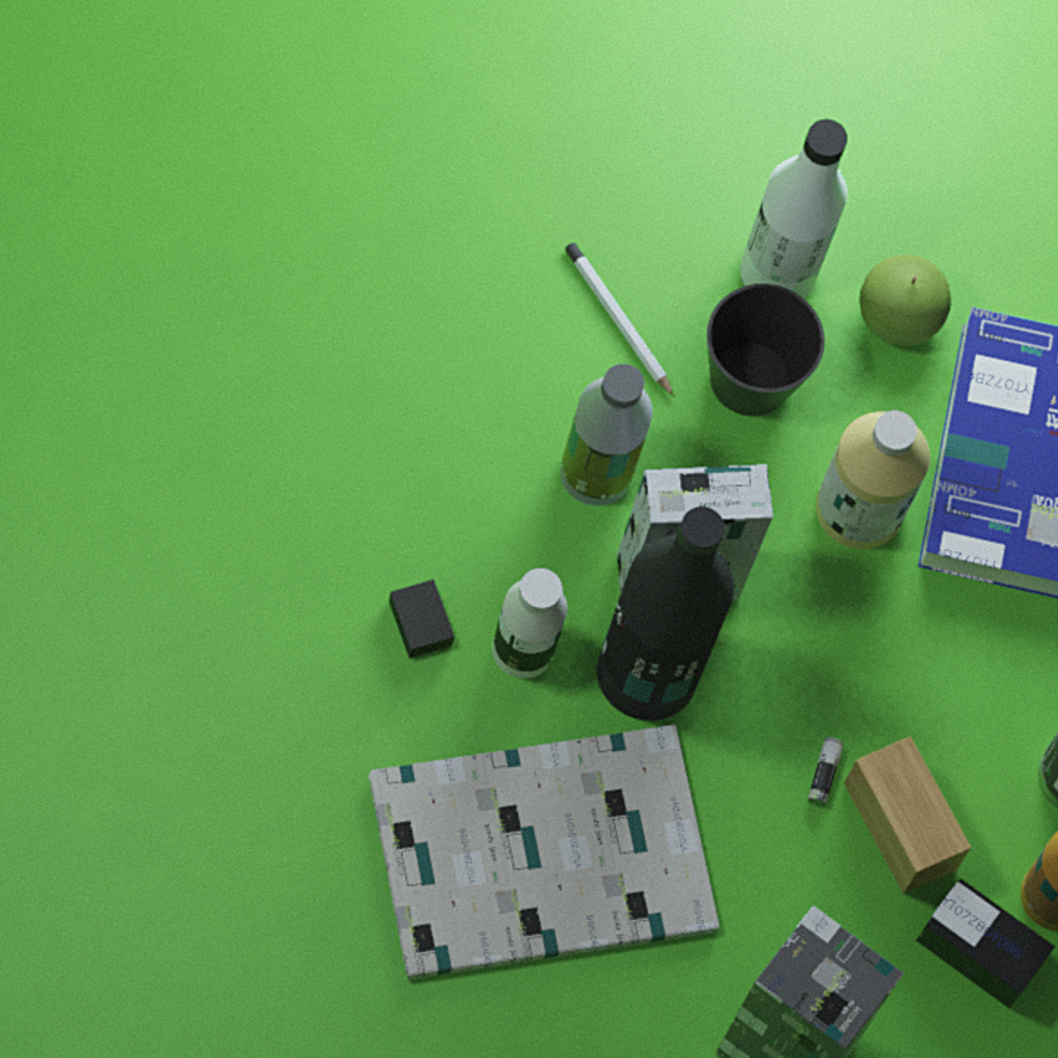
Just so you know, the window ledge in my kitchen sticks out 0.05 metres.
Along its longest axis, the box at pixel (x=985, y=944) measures 0.08 metres.
